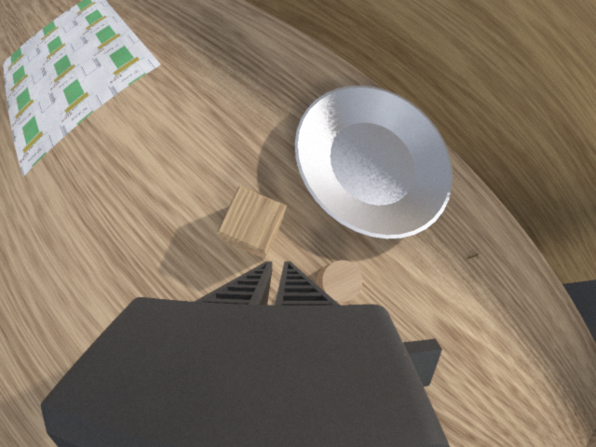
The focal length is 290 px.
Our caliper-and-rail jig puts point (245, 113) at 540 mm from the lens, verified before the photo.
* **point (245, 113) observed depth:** 540 mm
